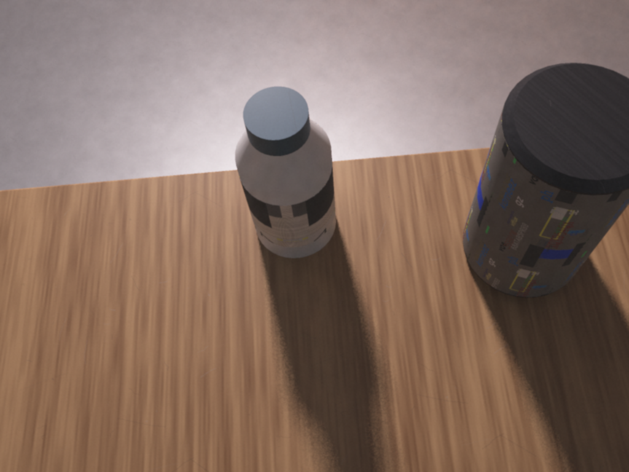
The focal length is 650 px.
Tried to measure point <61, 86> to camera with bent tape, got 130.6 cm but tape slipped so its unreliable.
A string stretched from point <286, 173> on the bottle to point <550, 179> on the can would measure 11.8 cm.
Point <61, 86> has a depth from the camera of 163.5 cm.
